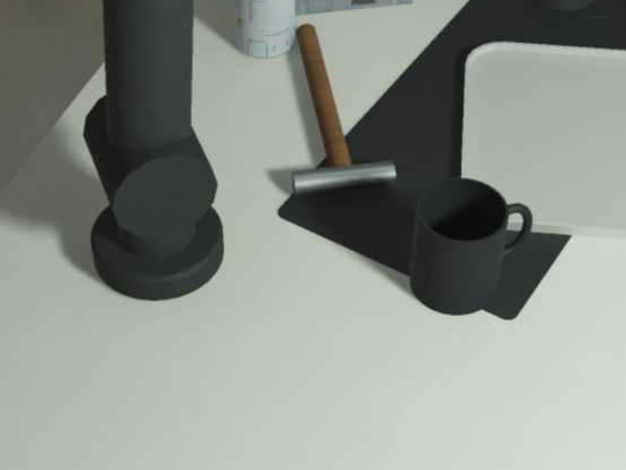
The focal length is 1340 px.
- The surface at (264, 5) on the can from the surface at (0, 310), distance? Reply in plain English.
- The straight-line distance between the surface at (264, 5) on the can and the surface at (0, 310) is 481 mm.
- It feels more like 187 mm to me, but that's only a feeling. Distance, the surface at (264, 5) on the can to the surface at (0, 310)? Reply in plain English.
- As the crow flies, the surface at (264, 5) on the can to the surface at (0, 310) is 481 mm.
